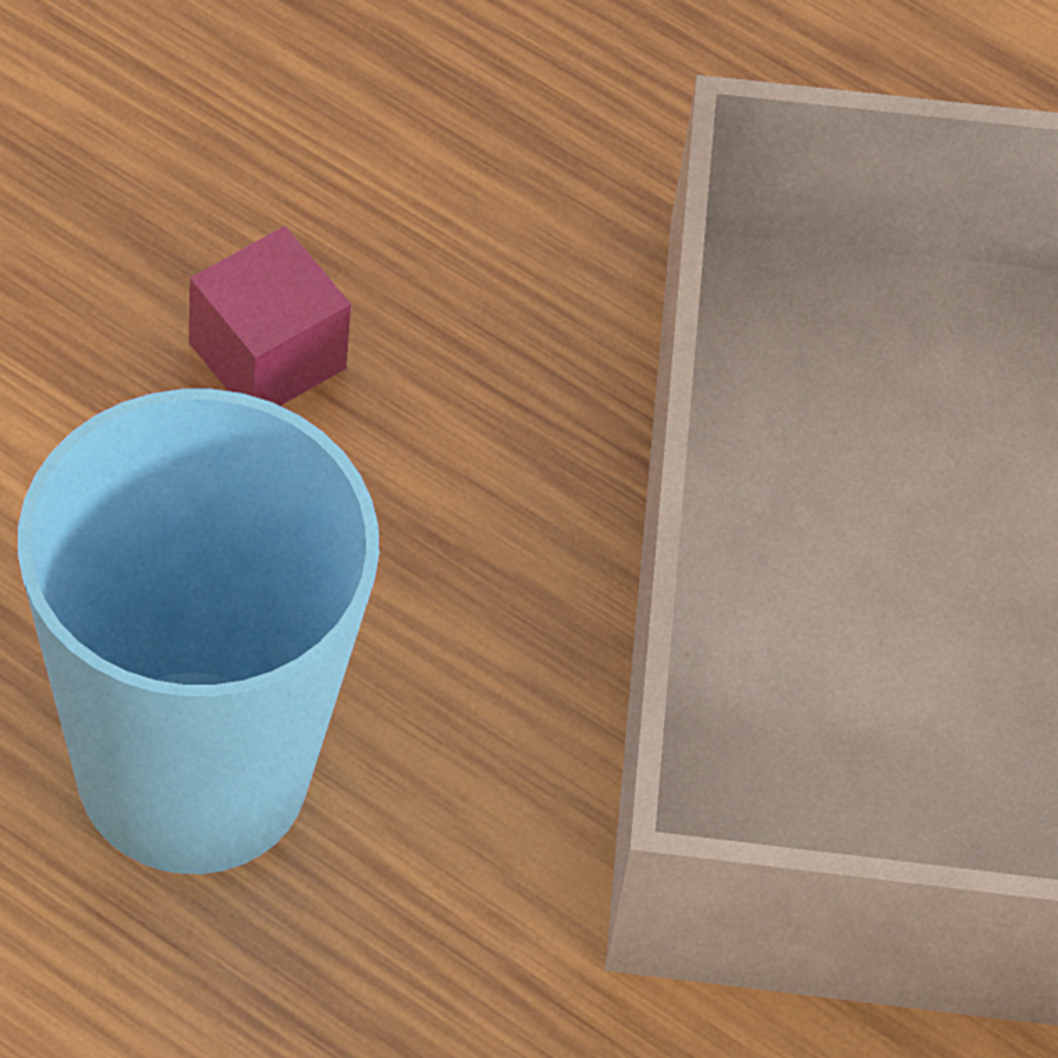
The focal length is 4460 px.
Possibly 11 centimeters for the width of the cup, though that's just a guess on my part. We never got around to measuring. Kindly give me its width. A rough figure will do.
8 centimeters.
